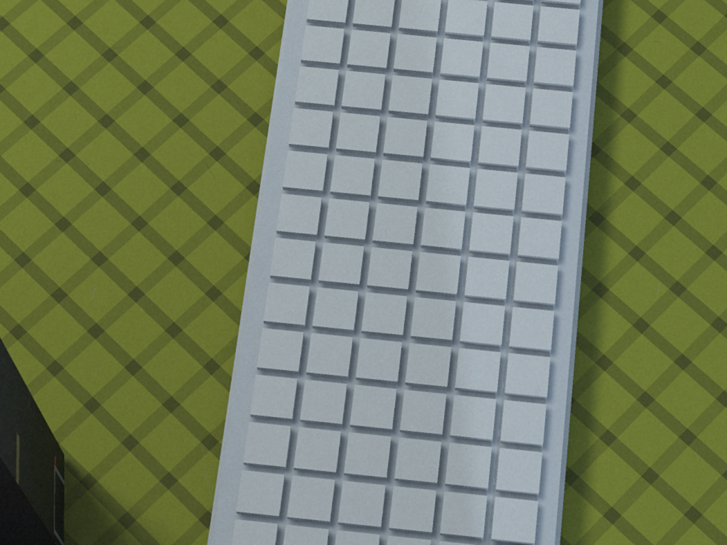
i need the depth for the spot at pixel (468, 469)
About 0.74 m.
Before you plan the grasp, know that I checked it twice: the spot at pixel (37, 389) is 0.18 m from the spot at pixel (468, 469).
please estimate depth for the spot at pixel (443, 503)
About 0.77 m.
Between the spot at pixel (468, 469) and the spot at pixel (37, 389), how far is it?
0.18 m.
